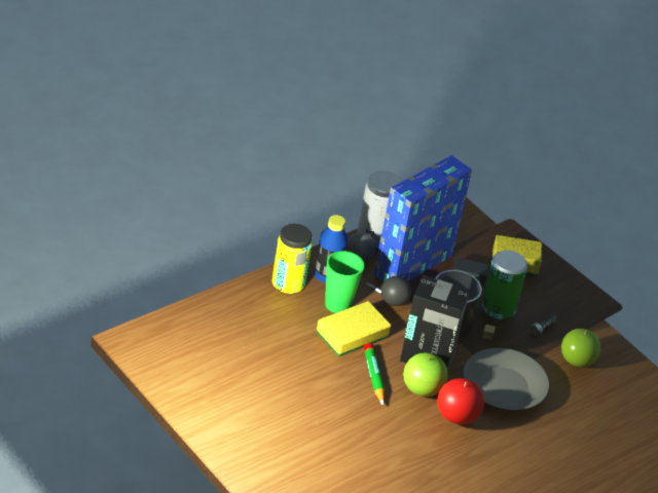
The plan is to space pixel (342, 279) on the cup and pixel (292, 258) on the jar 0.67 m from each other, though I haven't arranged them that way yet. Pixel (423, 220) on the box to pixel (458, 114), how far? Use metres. 1.73 m
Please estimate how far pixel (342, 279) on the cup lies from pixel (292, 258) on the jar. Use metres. 0.1 m
